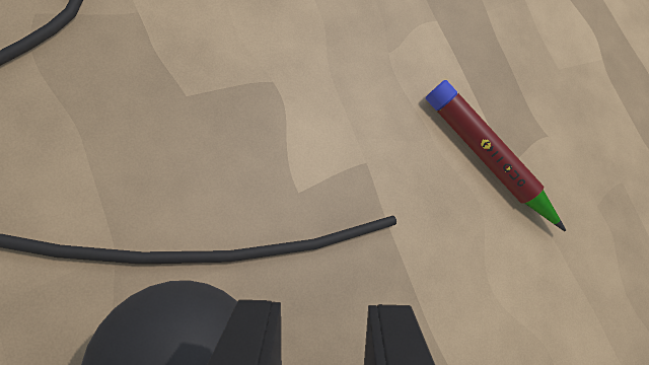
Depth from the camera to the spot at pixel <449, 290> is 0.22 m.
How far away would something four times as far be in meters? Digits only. 0.88
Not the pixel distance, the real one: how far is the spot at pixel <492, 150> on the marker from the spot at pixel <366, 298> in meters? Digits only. 0.112
